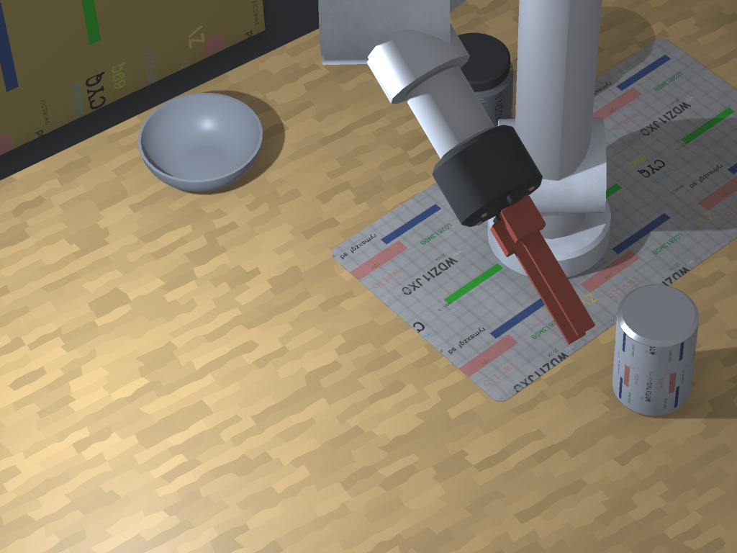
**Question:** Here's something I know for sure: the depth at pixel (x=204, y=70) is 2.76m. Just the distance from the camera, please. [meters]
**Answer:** 2.76

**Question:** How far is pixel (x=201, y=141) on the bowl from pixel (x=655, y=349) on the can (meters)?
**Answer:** 0.42

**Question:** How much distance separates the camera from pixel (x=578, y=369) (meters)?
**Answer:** 1.59

